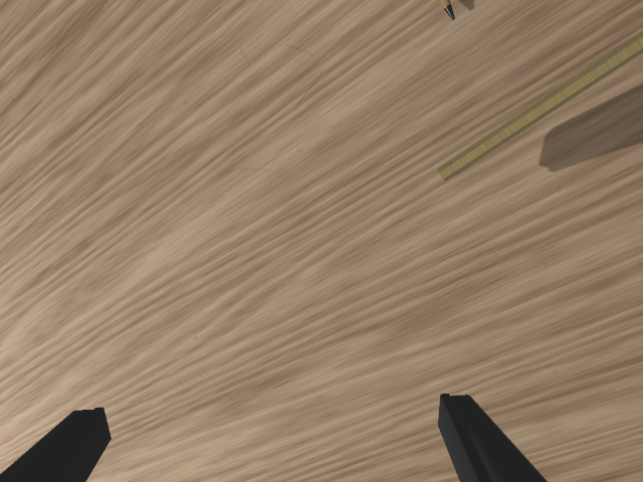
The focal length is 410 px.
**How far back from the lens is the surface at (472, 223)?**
0.157 m

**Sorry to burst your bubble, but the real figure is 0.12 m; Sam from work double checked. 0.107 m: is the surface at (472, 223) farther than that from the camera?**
yes

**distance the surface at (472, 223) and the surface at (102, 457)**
0.187 m

